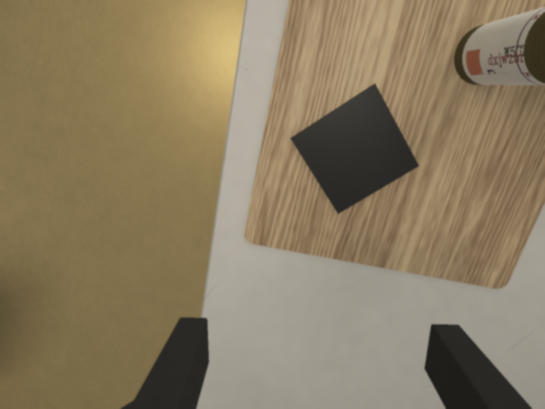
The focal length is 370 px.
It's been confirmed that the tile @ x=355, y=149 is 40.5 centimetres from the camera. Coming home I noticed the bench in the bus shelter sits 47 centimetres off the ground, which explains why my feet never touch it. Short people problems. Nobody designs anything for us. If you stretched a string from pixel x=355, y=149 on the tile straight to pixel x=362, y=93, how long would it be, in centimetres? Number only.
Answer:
5.9
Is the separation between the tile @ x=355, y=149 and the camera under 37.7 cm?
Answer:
No.
